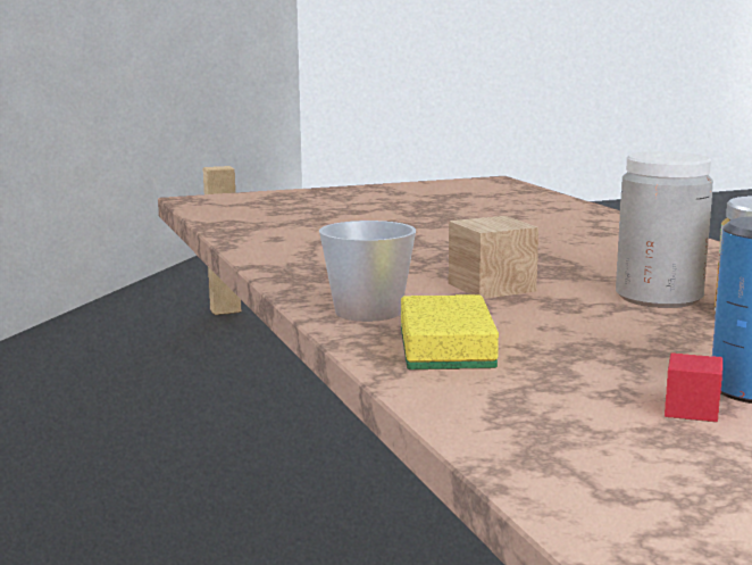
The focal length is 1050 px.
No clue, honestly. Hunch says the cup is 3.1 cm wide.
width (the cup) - 7 cm
